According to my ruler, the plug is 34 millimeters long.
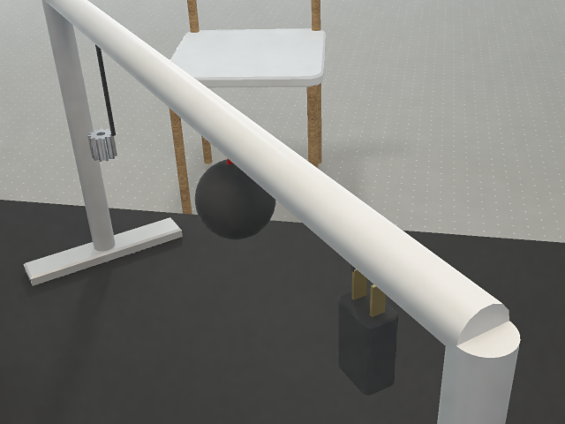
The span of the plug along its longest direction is 34 millimeters.
